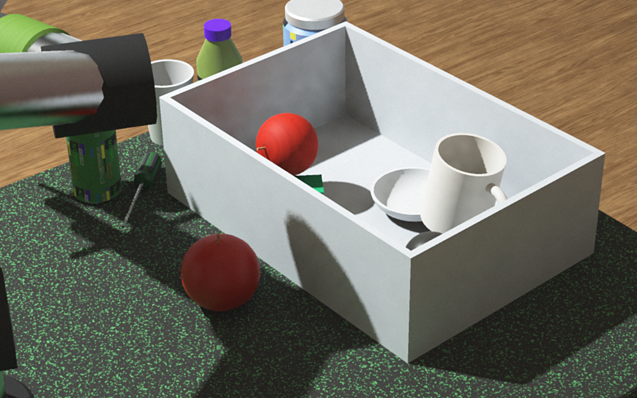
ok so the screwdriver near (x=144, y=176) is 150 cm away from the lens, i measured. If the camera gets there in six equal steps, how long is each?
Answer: 25 cm
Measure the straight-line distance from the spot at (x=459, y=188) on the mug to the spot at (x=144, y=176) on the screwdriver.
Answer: 35.2 cm
